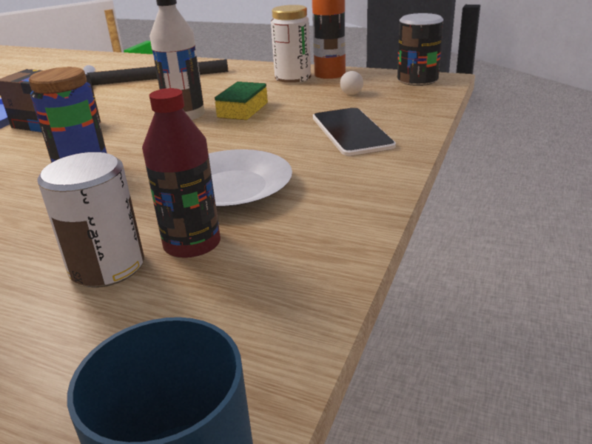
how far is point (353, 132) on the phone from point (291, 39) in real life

~28 cm

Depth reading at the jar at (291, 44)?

~99.1 cm

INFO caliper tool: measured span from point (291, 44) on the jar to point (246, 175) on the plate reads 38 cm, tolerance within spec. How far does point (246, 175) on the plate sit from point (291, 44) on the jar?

38 cm

